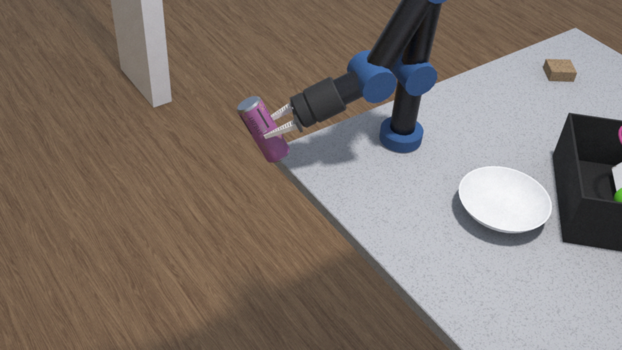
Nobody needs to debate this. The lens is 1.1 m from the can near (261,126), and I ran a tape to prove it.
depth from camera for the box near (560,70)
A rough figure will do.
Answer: about 1.4 m
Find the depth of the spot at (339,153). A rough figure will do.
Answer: about 1.2 m
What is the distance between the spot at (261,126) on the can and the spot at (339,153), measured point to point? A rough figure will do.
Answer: about 0.2 m
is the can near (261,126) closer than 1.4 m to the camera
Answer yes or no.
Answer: yes
